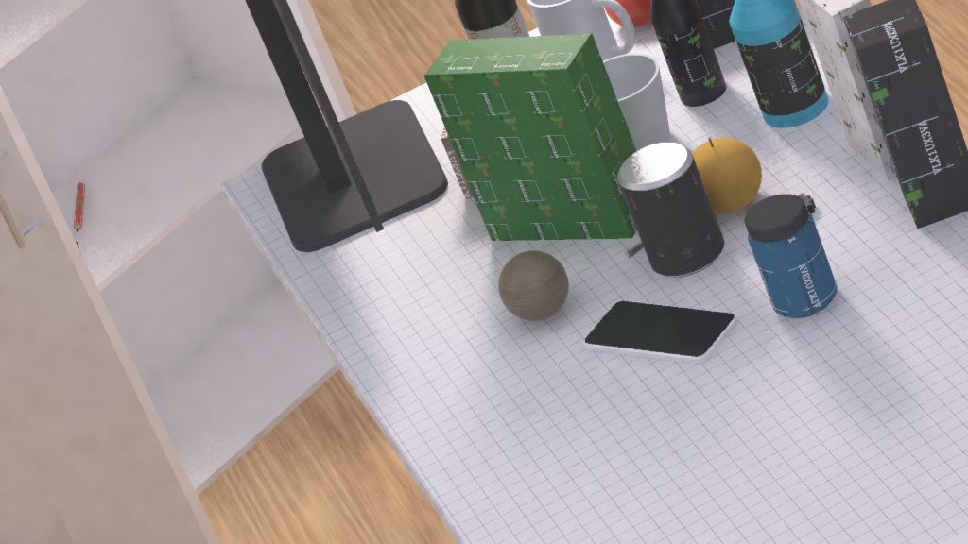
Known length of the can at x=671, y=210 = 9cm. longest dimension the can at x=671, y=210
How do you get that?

Physical size = 9.0 cm (from the question)
No estimate is needed, so the answer is 9.0 cm.
